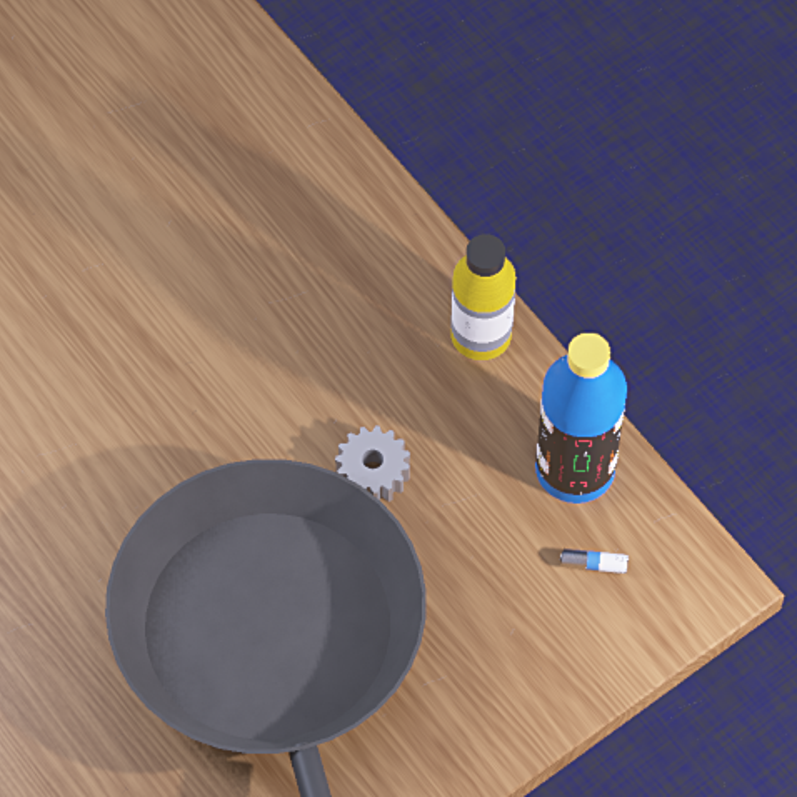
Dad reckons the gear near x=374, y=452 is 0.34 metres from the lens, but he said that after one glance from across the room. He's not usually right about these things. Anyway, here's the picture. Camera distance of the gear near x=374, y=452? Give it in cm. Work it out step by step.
Physical size ≈ 5.5 cm
Endpoints: (348, 441), (407, 479)
Size in pixels = √((407 − 348)² + (479 − 441)²) = 70 px
Focal length ≈ 3290 px
Depth = focal length × physical size ÷ size in pixels = 3290 × 5.5 ÷ 70 = 258.5 cm
